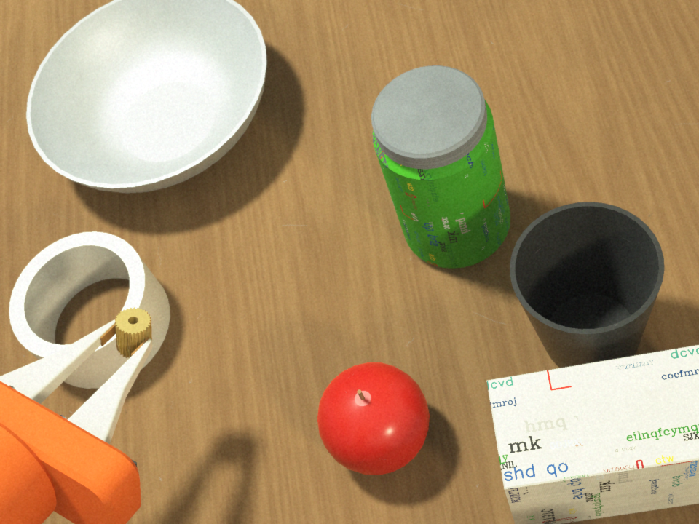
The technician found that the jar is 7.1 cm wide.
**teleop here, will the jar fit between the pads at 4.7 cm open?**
no

